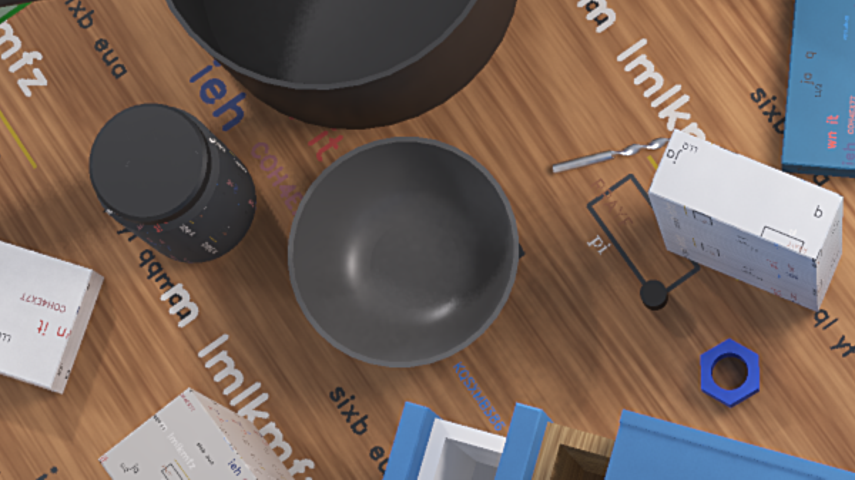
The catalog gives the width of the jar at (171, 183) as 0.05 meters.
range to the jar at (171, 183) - 1.08 meters
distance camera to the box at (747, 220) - 1.02 meters
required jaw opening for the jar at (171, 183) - 0.05 meters
